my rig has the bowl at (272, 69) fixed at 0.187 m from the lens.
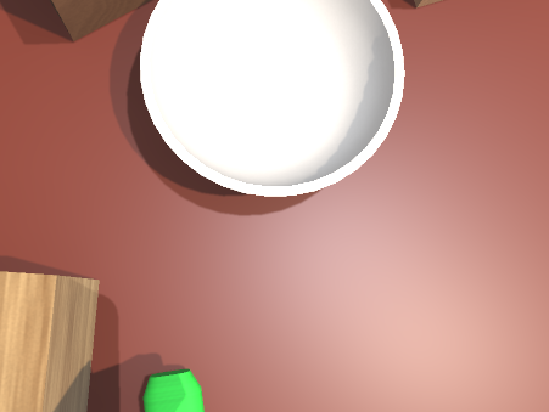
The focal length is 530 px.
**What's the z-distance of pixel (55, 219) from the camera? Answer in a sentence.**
The range from the camera to pixel (55, 219) is 0.173 m.

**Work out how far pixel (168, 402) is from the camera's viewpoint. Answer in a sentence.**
Along the camera's viewing axis, pixel (168, 402) is 0.157 m out.

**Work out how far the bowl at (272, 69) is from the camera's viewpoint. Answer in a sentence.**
In camera coordinates, the bowl at (272, 69) has a depth of 0.187 m.

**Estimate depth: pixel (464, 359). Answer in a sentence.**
The camera depth at pixel (464, 359) is 0.183 m.

